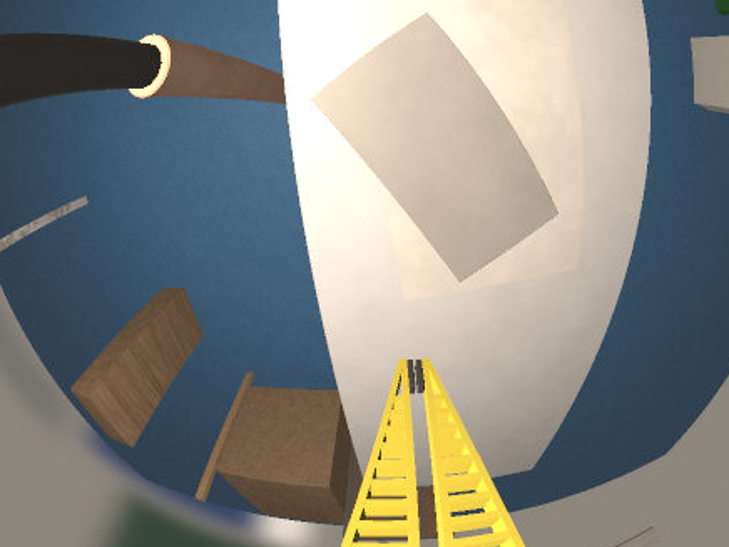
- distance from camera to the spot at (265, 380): 1.695m.
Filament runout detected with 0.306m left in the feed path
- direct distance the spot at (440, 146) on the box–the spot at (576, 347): 0.457m.
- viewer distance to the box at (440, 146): 0.269m.
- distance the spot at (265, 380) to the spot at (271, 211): 1.046m.
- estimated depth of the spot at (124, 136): 1.039m.
